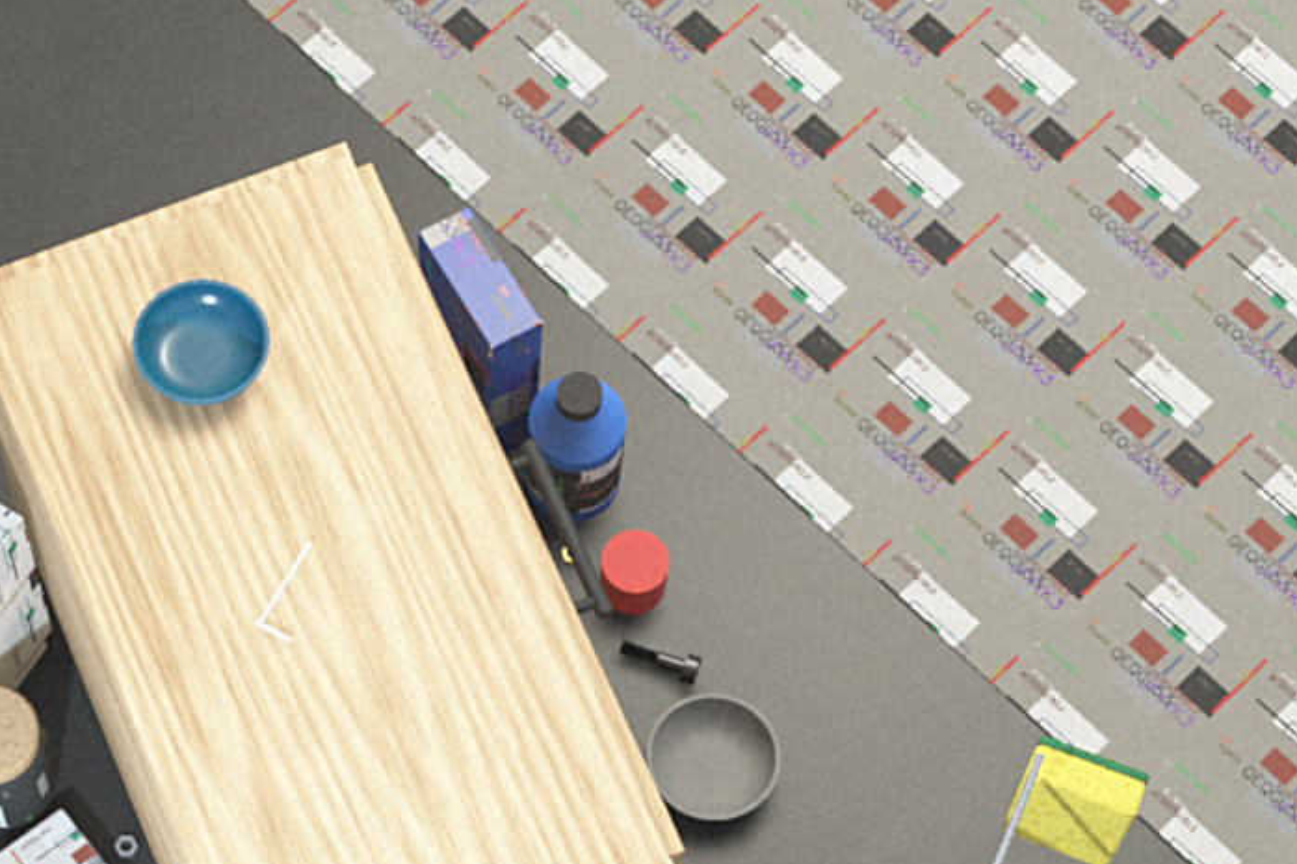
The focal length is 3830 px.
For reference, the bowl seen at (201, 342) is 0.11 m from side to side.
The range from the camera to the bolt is 3.52 m.
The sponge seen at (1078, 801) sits 3.13 m from the camera.
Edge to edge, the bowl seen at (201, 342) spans 0.11 m.
